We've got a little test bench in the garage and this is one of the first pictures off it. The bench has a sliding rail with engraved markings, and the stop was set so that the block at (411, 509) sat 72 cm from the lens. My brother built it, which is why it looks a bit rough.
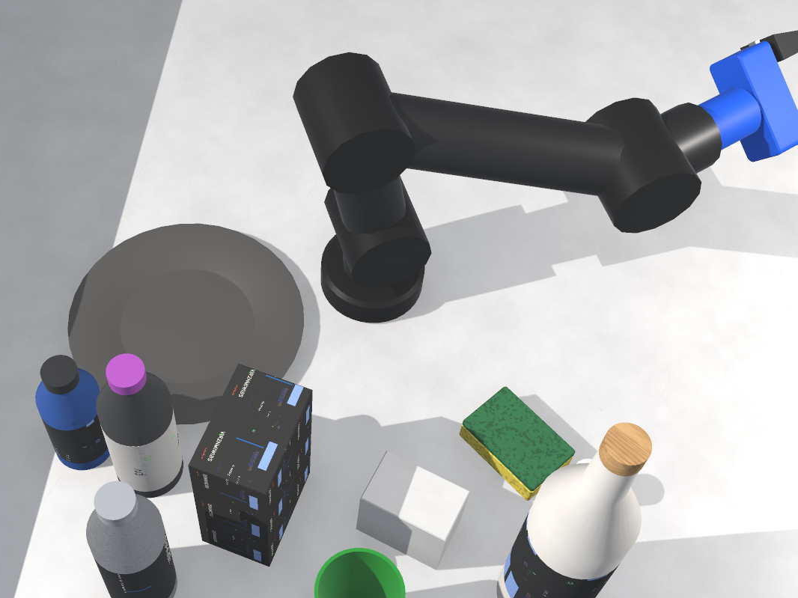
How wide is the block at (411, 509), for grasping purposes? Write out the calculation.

Depth = 72.0 cm (given)
Edges: (366, 487), (454, 531)
Size in the image = sqrt((454 - 366)^2 + (531 - 487)^2) = 98 px
Focal length: about 1140 px
Real size = depth * size in the image / focal length = 72.0 * 98 / 1140 = 6.2 cm
